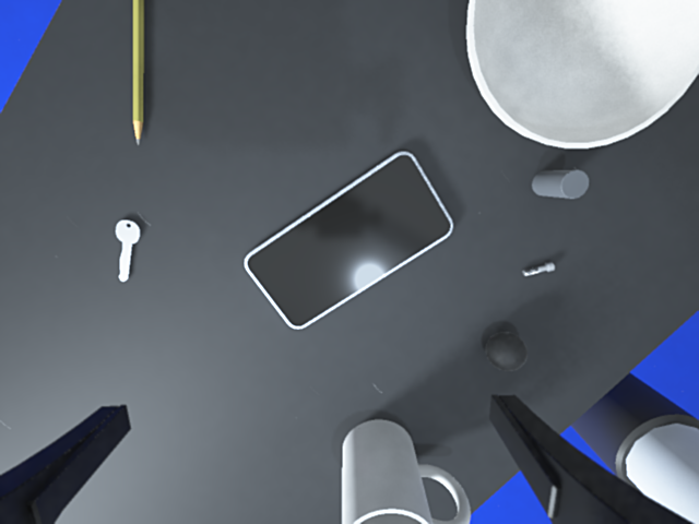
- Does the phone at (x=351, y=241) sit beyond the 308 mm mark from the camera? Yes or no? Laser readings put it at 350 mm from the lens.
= yes
